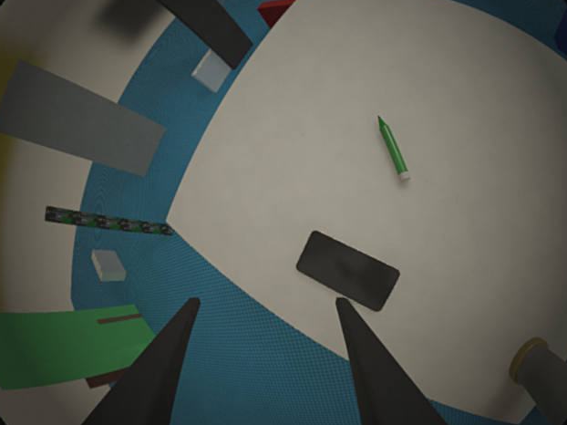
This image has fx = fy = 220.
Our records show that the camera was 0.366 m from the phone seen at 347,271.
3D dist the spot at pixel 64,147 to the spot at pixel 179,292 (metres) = 1.782
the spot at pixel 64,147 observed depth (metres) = 1.221
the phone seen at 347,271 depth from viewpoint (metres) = 0.366
